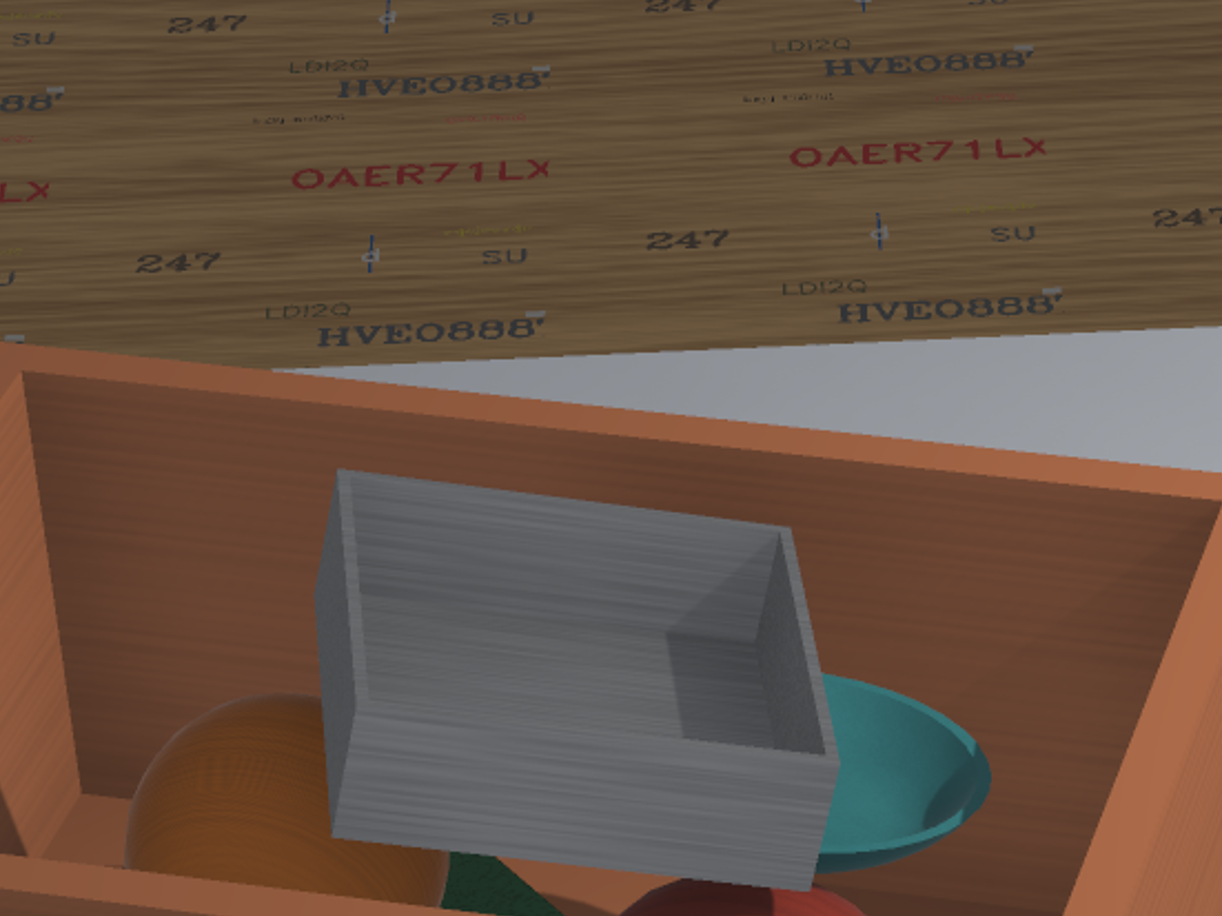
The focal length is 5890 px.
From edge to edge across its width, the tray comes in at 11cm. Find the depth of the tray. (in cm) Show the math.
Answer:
Real span ≈ 11.0 cm (from the question)
Opposite edges: (317, 651), (828, 710)
Apparent span = √((828 − 317)² + (710 − 651)²) = 514 px
Depth = focal length × real span ÷ apparent span = 5890 × 11.0 ÷ 514 = 126.1 cm
